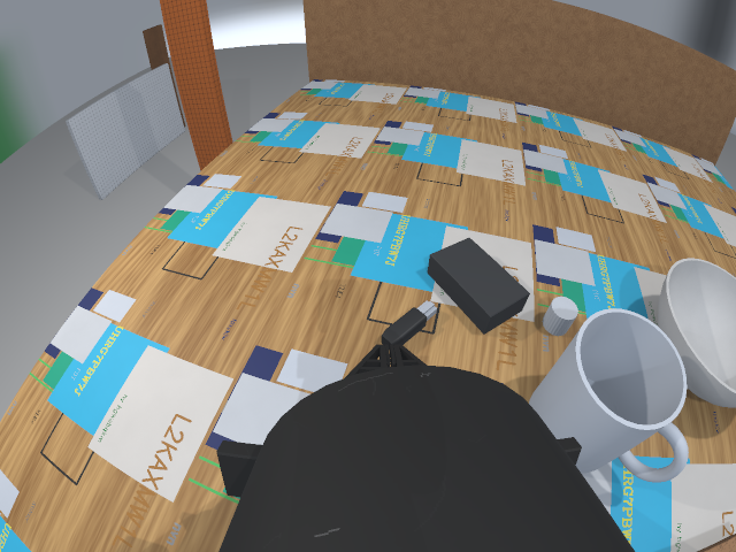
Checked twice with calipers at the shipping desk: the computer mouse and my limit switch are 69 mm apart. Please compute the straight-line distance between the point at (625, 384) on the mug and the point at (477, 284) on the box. Somewhere around 148 mm.
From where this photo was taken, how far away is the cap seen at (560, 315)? Depth: 278 mm.
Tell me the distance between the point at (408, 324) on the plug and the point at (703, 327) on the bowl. Roughly 324 mm in a straight line.
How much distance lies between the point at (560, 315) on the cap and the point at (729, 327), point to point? ~225 mm
